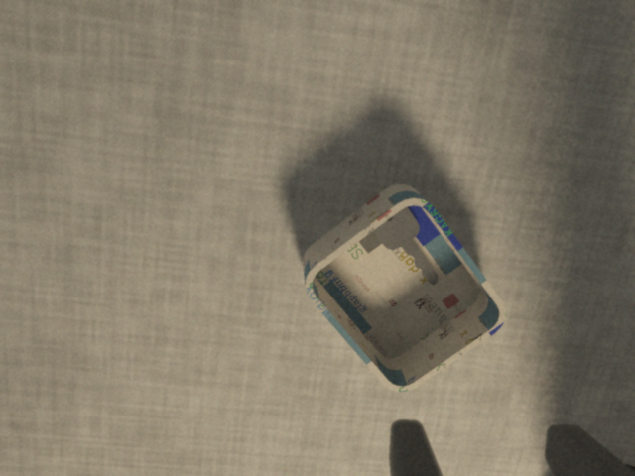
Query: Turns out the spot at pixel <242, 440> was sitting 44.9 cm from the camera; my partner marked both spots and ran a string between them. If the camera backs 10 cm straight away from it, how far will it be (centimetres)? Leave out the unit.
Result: 54.9
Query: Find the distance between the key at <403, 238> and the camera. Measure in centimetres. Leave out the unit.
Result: 39.6
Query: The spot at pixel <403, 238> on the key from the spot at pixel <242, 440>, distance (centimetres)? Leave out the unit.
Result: 21.4
